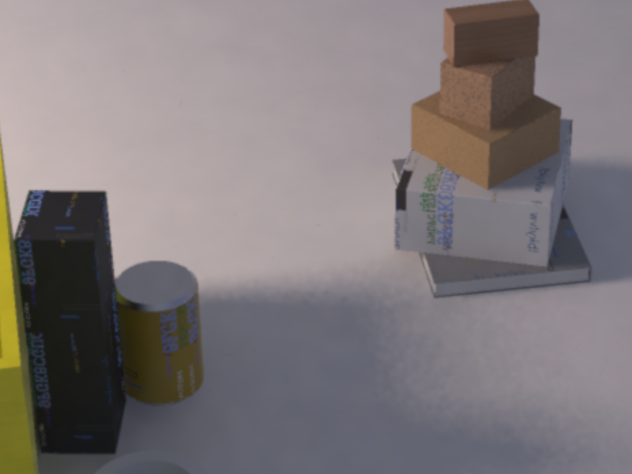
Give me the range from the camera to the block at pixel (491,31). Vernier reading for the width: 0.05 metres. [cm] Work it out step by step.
True size ≈ 5.0 cm (given)
Edge pixels: (487, 3), (494, 59)
Size in the image = √((494 − 487)² + (59 − 3)²) = 56 px
Focal length ≈ 2040 px
Depth = focal length × true size ÷ size in the image = 2040 × 5.0 ÷ 56 = 182.1 cm
